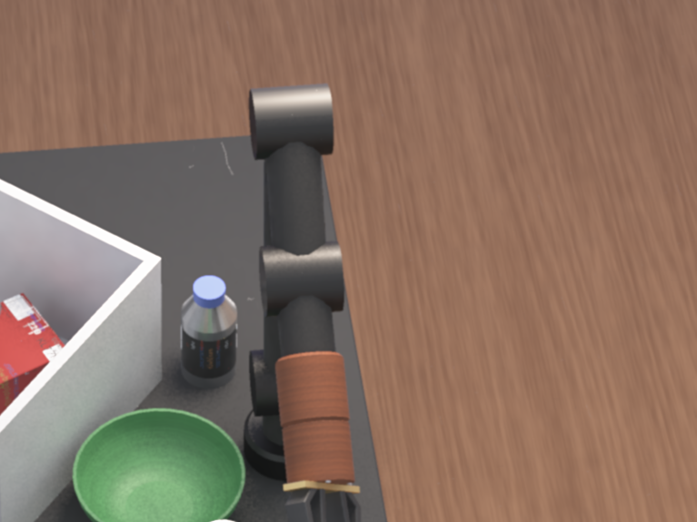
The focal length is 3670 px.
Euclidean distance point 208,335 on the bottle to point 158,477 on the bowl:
14cm
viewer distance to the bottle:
346cm
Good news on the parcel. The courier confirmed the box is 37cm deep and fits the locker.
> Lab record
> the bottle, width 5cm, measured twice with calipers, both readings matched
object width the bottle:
5cm
